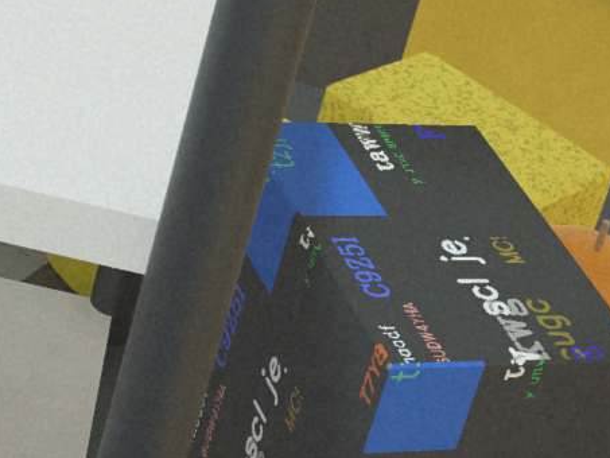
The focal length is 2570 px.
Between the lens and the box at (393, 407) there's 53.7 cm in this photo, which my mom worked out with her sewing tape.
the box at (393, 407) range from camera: 53.7 cm.
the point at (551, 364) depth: 54.7 cm.
